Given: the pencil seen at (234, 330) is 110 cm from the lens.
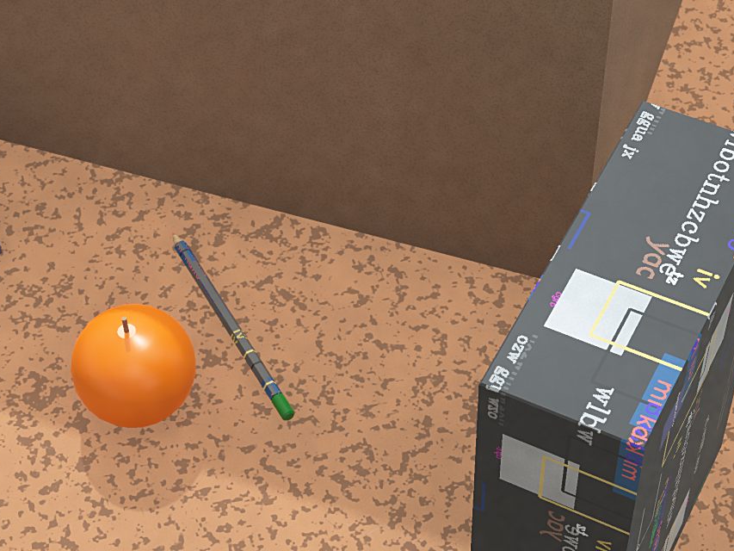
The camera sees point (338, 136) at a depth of 109.4 cm.
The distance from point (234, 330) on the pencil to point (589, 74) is 27.4 cm.
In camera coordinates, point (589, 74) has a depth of 98.4 cm.
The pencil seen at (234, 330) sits 110 cm from the camera.
